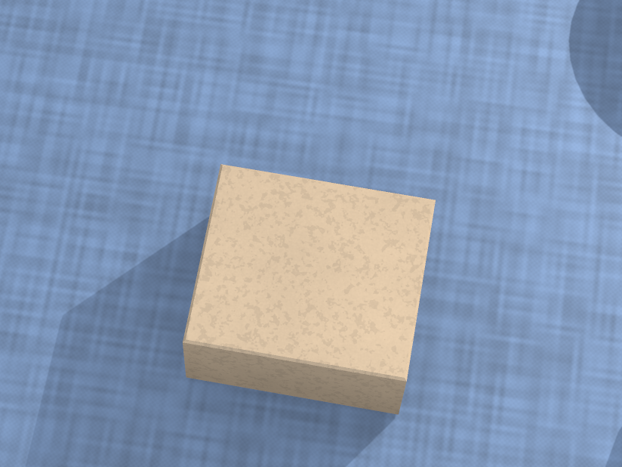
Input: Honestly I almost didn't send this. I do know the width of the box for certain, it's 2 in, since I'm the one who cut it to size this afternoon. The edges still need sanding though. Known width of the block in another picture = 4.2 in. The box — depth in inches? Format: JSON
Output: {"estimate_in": 16}
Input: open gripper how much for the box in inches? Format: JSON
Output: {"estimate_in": 2}
